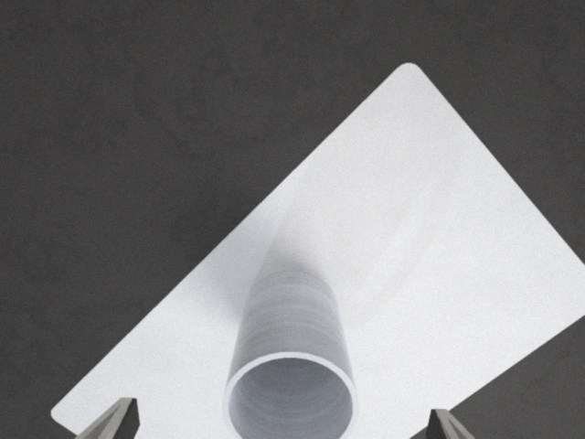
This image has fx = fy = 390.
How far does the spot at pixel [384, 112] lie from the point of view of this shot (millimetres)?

224

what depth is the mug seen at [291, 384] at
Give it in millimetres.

242

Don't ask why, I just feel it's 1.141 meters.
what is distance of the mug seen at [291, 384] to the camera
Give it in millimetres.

242

